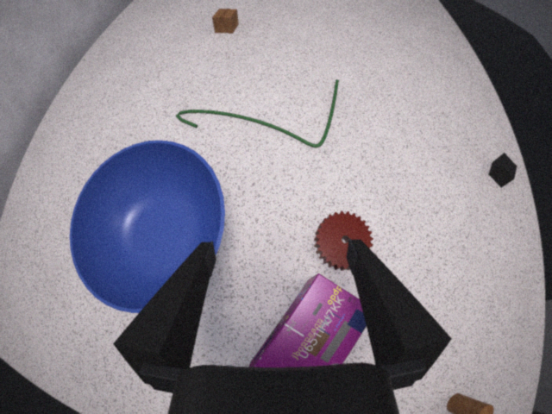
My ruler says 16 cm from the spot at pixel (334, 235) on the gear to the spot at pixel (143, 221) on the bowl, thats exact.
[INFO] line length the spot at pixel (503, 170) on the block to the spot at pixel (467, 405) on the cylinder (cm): 24
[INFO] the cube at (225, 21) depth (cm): 28.7
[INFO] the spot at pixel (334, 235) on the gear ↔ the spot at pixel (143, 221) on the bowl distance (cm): 16
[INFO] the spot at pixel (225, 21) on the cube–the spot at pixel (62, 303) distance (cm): 38.3
